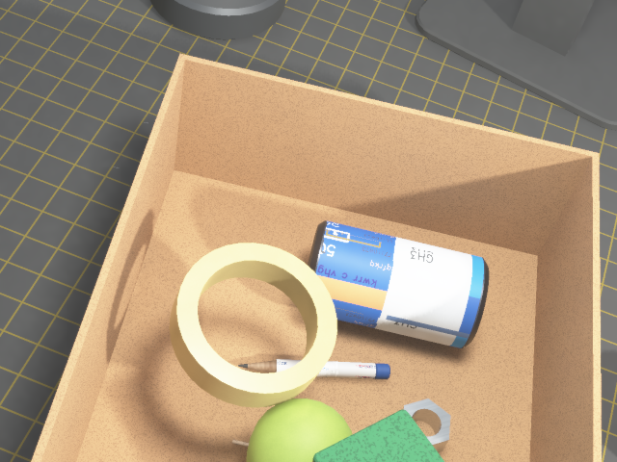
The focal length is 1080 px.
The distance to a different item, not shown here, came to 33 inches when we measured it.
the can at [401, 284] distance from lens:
29 inches
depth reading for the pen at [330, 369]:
29 inches
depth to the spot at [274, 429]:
25 inches
